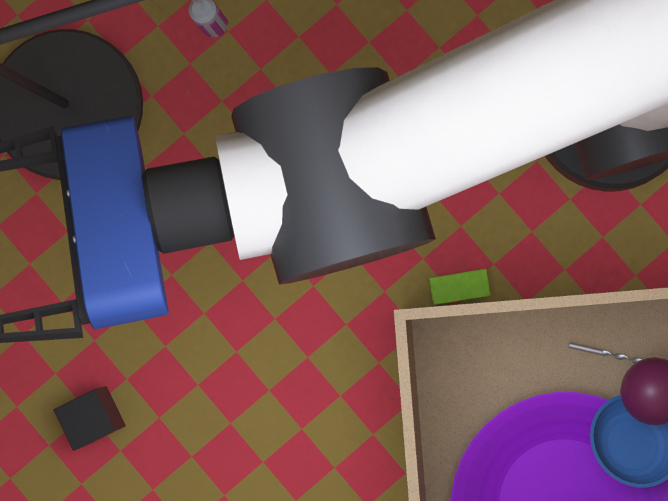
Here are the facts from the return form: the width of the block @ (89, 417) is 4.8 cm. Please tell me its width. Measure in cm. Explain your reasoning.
Actual size ≈ 4.8 cm (from the question)
No estimate is needed, so the answer is 4.8 cm.
